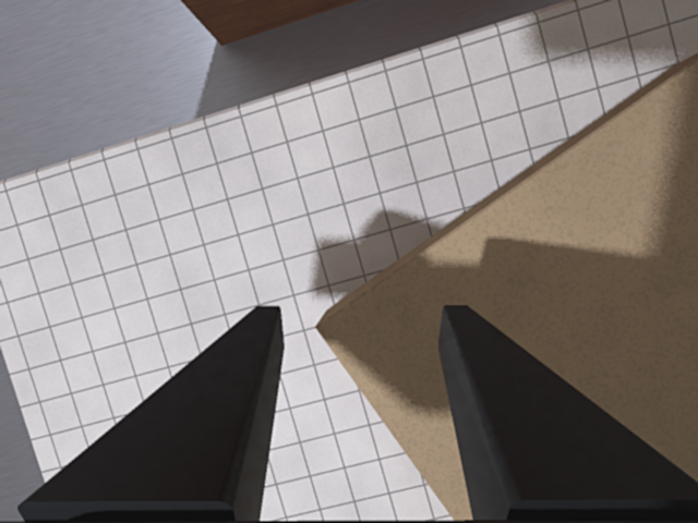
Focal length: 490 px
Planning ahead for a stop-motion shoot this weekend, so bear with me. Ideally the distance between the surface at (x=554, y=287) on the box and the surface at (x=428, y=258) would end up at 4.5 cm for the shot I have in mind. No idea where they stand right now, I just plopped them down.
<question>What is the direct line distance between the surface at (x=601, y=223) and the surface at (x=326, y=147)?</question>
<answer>10.8 cm.</answer>
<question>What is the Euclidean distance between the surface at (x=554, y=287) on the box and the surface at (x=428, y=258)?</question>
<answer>4.4 cm.</answer>
